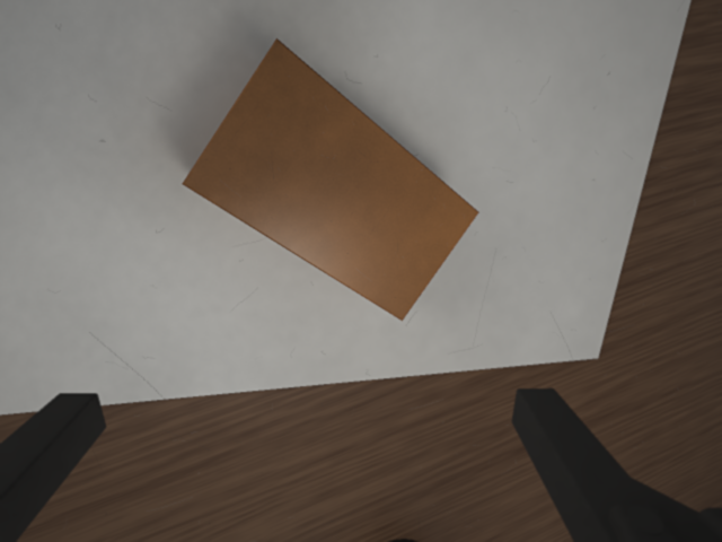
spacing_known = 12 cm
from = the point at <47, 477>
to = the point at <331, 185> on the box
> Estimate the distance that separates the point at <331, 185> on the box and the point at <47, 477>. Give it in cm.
12 cm.
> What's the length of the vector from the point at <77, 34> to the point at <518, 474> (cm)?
35.2 cm.
